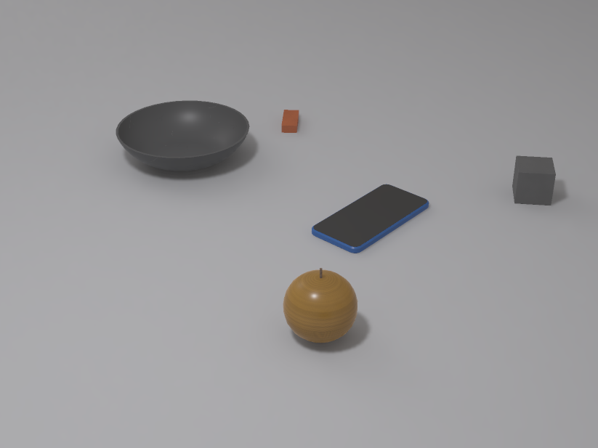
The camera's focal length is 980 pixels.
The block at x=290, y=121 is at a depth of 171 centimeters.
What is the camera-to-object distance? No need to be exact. 171 centimeters
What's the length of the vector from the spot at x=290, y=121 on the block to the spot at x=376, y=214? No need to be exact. 34 centimeters
